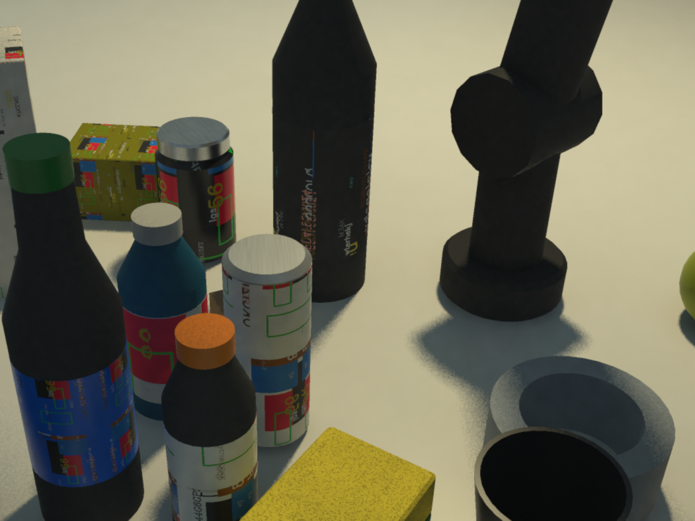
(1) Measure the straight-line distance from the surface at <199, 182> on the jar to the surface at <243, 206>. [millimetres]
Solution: 135
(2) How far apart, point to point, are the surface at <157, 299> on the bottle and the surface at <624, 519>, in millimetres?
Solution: 292
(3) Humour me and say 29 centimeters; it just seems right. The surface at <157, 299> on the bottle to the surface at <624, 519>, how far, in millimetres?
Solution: 292
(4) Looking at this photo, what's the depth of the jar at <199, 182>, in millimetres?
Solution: 722
